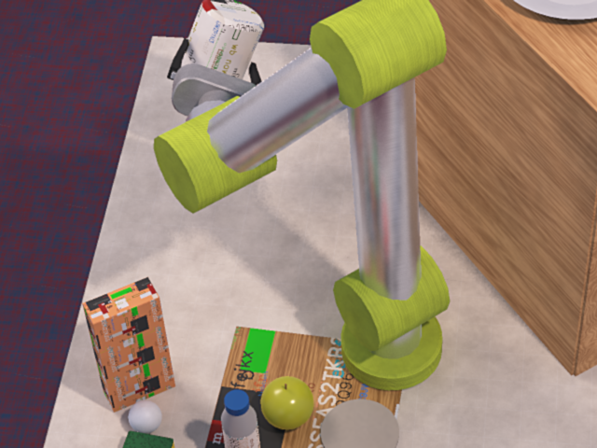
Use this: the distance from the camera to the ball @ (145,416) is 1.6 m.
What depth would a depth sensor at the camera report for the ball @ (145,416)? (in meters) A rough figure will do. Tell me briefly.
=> The scene depth at the ball @ (145,416) is 1.6 m.
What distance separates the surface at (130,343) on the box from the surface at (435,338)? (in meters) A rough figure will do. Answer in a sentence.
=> As the crow flies, the surface at (130,343) on the box to the surface at (435,338) is 0.3 m.
